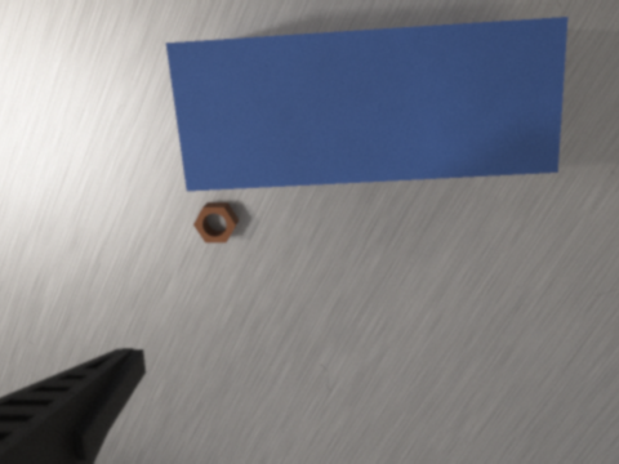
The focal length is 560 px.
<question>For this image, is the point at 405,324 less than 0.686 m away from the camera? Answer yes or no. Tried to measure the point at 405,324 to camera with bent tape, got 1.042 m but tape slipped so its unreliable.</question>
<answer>yes</answer>
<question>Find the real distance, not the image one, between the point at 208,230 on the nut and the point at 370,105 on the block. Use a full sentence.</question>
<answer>As the crow flies, the point at 208,230 on the nut to the point at 370,105 on the block is 0.105 m.</answer>
